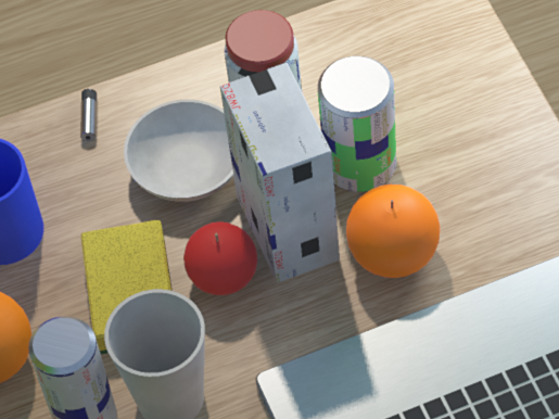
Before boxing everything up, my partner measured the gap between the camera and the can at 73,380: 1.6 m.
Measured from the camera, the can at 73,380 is 1.6 m away.
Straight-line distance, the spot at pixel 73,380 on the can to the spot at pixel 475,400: 0.3 m.
